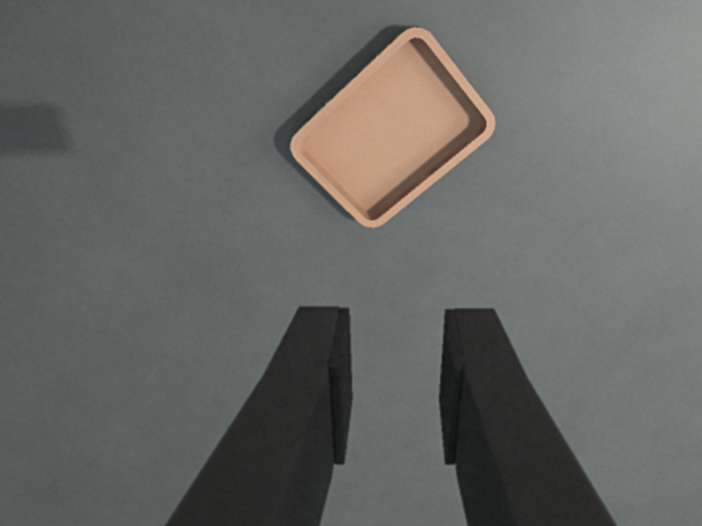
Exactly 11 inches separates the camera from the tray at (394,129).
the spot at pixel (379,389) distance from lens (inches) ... 14.8
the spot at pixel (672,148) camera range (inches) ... 10.7
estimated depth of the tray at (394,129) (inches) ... 11
